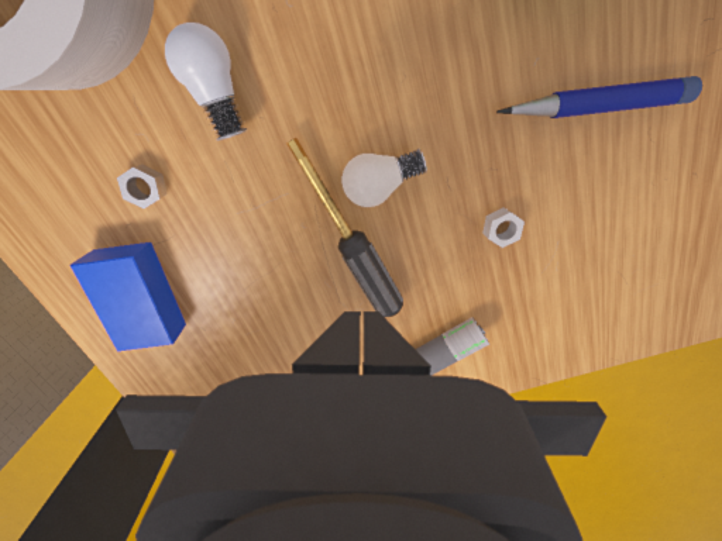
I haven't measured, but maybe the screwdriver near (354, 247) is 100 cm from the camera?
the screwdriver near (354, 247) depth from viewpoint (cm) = 20.3
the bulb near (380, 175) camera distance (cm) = 17.9
